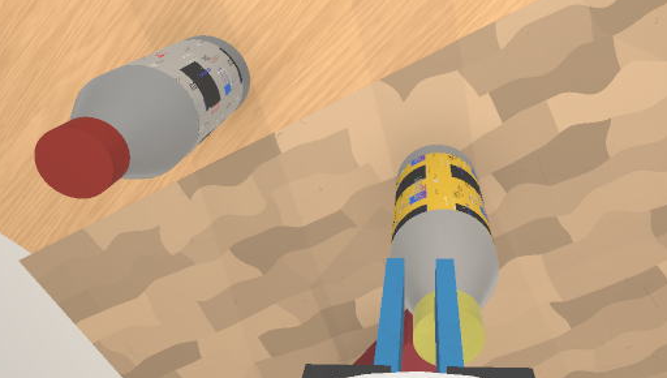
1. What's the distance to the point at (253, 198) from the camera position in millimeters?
Approximately 384 millimetres.
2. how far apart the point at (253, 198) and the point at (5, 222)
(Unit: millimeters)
Approximately 178 millimetres.
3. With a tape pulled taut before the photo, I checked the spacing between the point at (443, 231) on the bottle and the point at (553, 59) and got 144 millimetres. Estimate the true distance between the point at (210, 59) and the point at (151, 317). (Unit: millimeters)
Approximately 226 millimetres.
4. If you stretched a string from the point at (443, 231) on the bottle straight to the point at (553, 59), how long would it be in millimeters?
144 millimetres.
